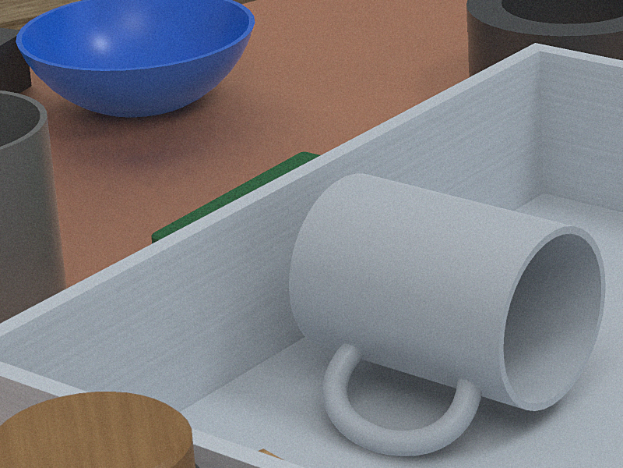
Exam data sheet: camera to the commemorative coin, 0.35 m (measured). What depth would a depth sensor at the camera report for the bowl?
~1.36 m
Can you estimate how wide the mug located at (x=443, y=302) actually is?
~0.12 m
